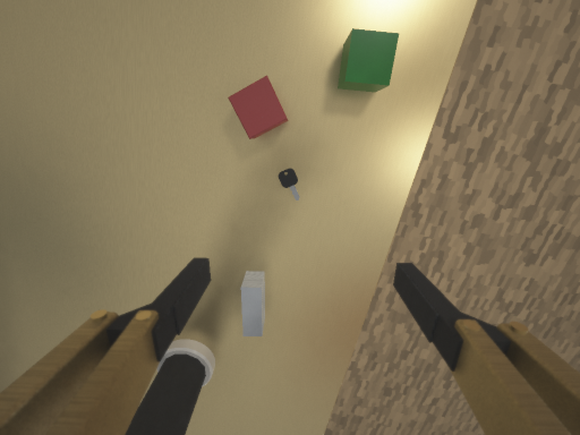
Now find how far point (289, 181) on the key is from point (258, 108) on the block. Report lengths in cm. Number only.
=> 9.8
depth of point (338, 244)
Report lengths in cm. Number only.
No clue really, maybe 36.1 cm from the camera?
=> 35.6
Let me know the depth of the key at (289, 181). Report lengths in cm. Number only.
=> 32.6
